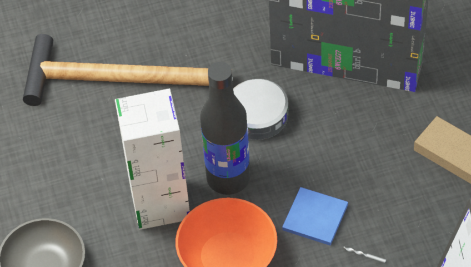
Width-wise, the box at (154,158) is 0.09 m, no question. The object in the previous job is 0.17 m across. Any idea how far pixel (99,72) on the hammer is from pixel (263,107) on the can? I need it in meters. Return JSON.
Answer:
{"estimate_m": 0.31}
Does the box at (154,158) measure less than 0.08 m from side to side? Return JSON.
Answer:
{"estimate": false}
